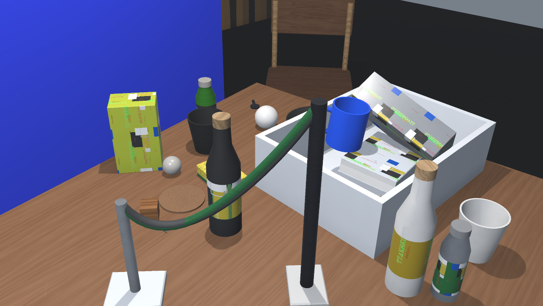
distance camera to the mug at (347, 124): 1014 millimetres.
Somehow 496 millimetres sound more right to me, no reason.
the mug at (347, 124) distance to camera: 1014 millimetres.
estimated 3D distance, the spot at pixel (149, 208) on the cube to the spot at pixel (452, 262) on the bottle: 529 millimetres.
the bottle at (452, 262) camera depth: 789 millimetres.
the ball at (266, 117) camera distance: 1260 millimetres.
